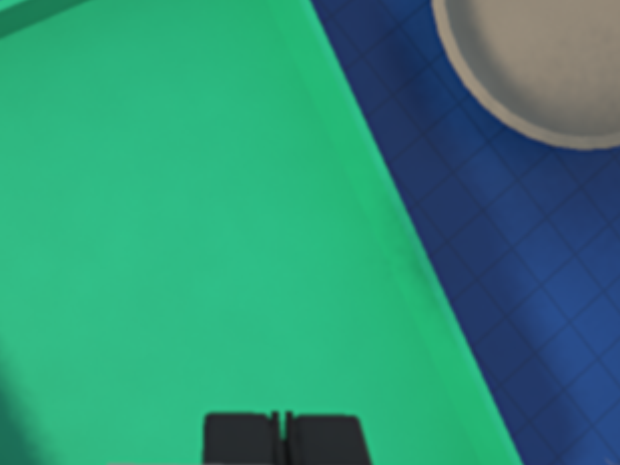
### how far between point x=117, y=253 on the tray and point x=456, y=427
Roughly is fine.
9 centimetres

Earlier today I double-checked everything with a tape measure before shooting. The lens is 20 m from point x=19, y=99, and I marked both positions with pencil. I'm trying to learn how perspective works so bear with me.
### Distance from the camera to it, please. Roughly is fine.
Roughly 20 centimetres. The 20 m figure must have the wrong number or unit.

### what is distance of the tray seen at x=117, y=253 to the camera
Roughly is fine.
It's 20 centimetres away.

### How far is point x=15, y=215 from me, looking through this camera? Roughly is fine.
About 20 centimetres from the camera.

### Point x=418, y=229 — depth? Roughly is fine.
Roughly 23 centimetres from the viewpoint.

